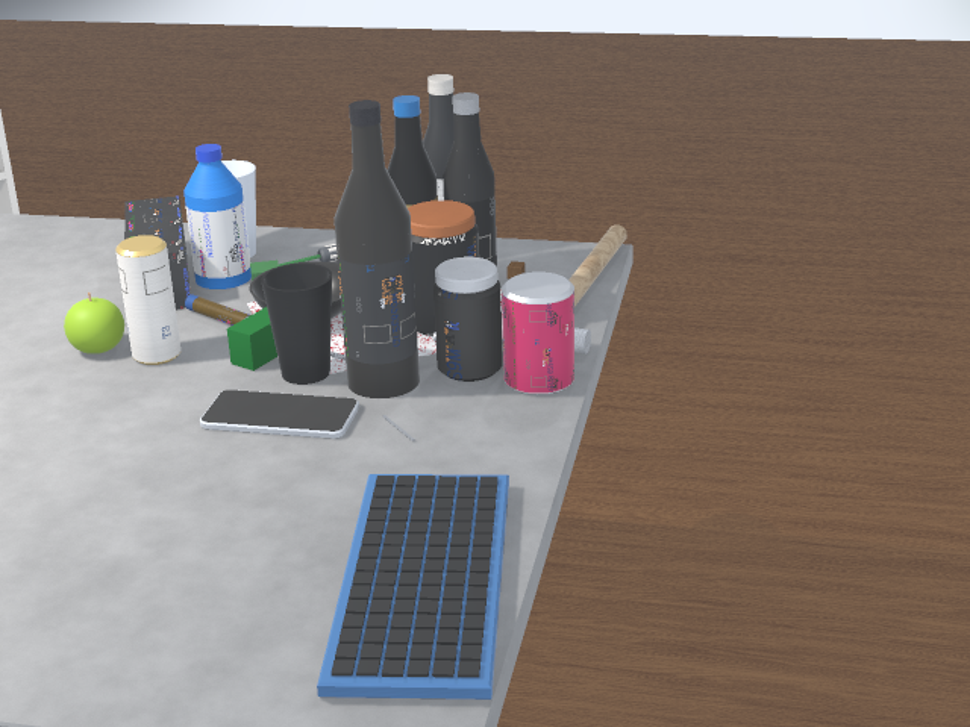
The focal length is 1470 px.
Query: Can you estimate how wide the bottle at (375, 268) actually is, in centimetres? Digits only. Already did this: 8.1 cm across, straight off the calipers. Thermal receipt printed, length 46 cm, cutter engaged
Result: 8.1
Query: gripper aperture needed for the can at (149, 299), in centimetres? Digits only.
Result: 5.6
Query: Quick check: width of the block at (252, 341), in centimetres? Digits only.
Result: 5.1
